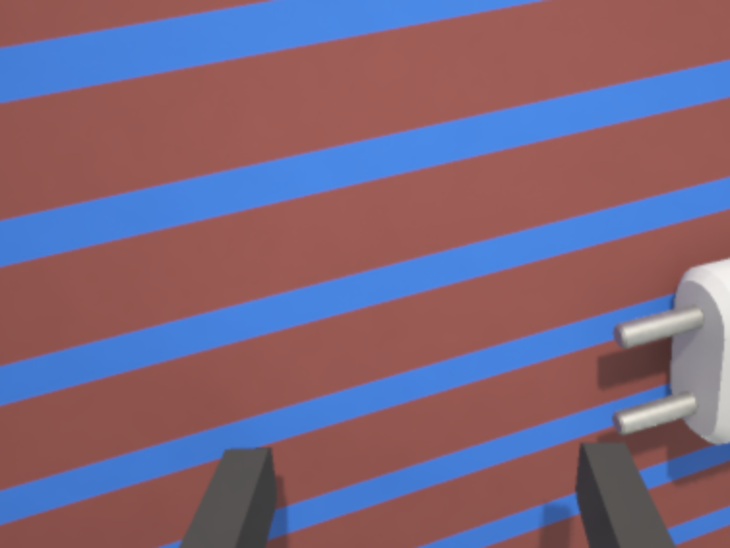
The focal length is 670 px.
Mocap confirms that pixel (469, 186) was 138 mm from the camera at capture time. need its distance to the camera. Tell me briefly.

138 mm, as you mentioned.

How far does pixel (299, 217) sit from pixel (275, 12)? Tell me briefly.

It comes to 39 mm.

